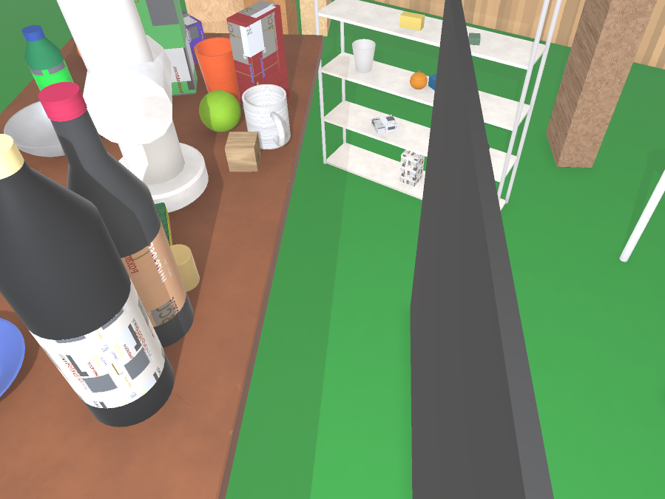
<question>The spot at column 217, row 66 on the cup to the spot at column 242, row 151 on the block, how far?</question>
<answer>174 mm or so.</answer>
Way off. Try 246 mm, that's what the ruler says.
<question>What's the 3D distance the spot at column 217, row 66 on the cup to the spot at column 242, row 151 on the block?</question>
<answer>I'll go with the given 246 mm.</answer>
